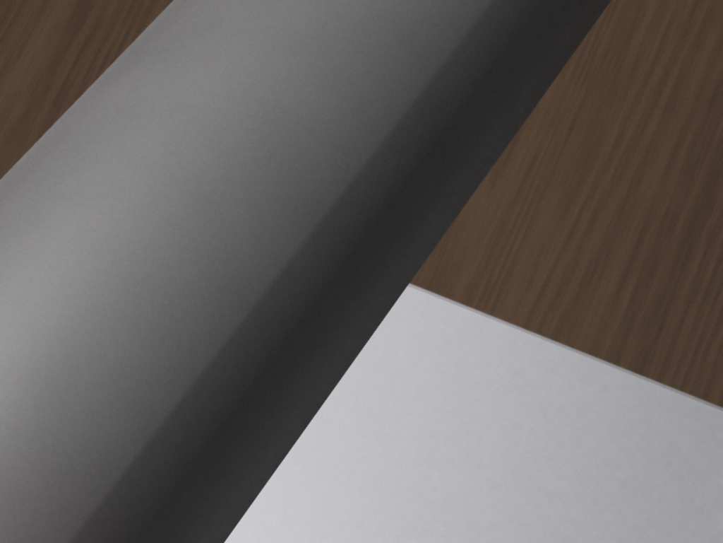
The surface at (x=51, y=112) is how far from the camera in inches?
74.7
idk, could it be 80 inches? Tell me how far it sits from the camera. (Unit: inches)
74.7
